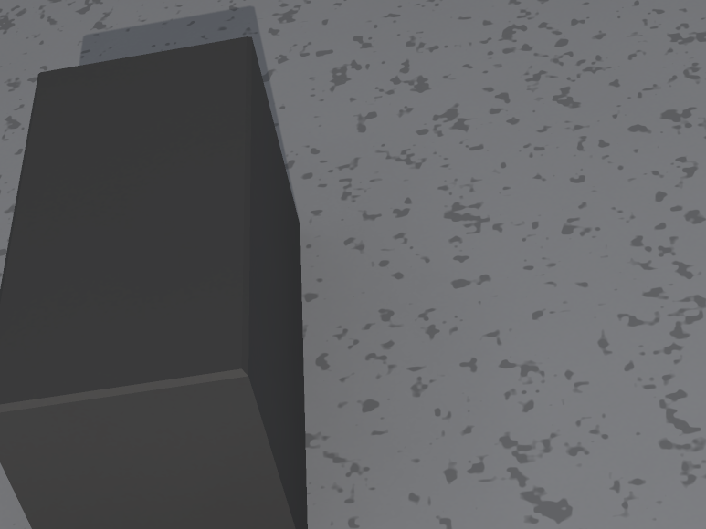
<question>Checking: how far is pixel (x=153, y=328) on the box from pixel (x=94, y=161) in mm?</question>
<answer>44</answer>
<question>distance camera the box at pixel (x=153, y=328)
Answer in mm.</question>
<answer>234</answer>
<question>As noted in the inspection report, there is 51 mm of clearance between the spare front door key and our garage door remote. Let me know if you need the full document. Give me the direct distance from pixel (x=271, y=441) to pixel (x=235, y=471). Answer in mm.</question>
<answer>7</answer>
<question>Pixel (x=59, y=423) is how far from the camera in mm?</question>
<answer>230</answer>
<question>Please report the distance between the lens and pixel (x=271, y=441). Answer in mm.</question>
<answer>237</answer>
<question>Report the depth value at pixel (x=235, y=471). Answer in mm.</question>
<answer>238</answer>
